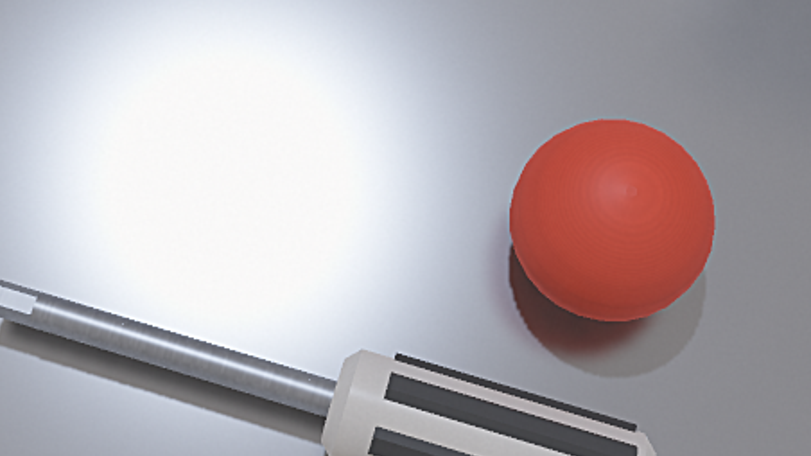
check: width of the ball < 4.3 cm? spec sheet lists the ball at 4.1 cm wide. yep
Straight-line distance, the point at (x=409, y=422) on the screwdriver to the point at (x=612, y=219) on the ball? 5.7 cm
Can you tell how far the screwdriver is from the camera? 31.6 cm
